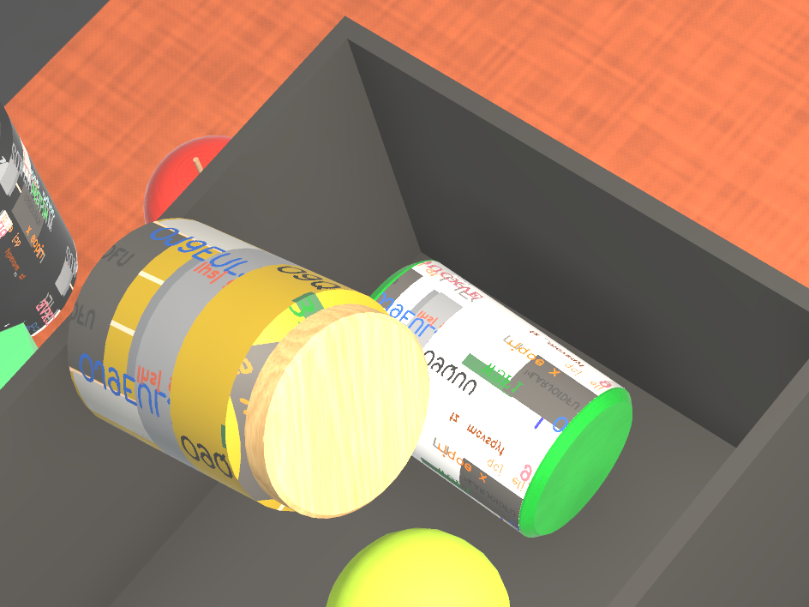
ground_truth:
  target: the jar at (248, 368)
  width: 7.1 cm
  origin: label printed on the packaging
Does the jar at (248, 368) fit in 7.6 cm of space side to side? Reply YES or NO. YES
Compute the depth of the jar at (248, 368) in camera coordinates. 95.9 cm.
